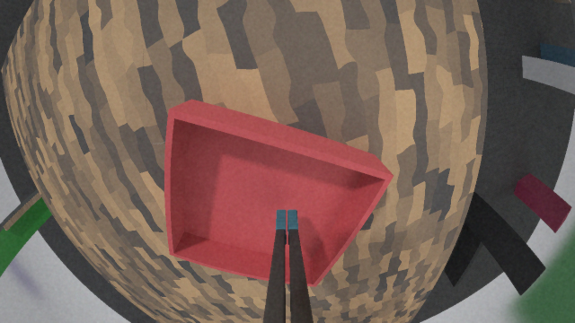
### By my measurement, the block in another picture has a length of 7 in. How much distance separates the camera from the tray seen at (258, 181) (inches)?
5.1 in

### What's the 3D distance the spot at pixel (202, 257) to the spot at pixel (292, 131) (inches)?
4.5 in

